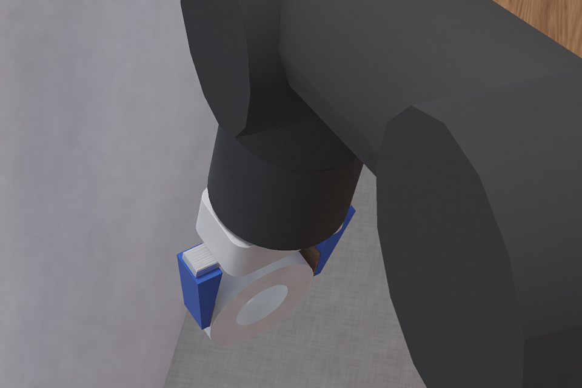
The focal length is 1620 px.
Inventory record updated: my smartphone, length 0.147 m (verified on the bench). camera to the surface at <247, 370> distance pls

Approx. 1.999 m

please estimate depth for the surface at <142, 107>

Approx. 1.622 m

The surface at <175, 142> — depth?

Approx. 1.829 m

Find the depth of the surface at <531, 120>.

Approx. 0.413 m

